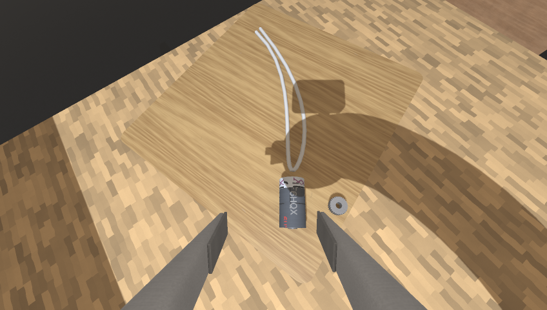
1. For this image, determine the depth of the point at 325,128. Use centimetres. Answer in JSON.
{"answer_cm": 30.7}
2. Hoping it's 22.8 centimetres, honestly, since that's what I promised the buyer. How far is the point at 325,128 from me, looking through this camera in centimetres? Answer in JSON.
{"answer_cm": 30.7}
